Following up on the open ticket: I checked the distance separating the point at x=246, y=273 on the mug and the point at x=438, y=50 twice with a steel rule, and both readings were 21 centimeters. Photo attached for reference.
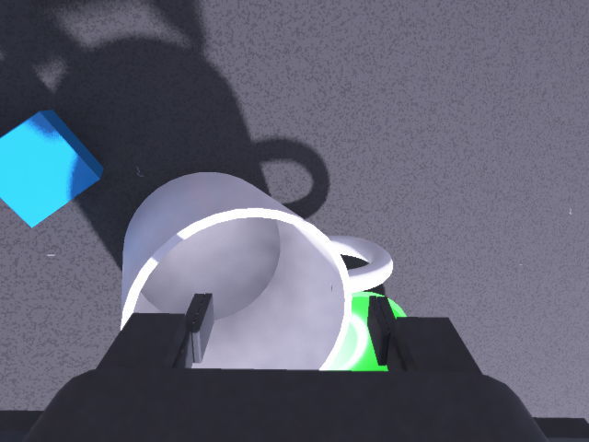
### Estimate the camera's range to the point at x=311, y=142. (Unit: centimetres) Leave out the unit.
29

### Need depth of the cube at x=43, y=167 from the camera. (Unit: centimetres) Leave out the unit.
20.2

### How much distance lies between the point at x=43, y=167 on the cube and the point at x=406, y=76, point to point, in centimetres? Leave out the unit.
23.6

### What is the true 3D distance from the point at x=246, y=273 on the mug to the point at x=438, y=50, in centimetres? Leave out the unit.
21

